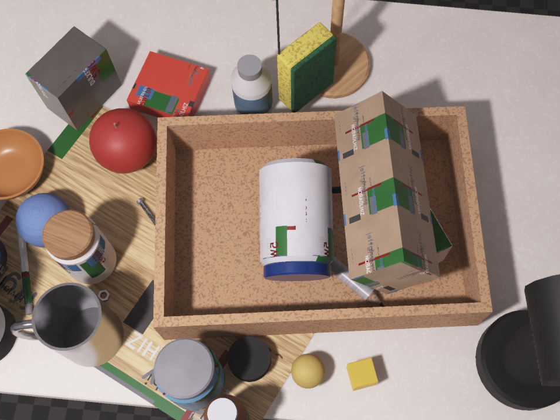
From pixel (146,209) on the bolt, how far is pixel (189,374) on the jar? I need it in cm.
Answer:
25.4
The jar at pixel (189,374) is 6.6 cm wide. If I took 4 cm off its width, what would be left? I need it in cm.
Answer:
2.6
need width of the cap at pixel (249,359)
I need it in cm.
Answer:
5
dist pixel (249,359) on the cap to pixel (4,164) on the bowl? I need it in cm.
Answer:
41
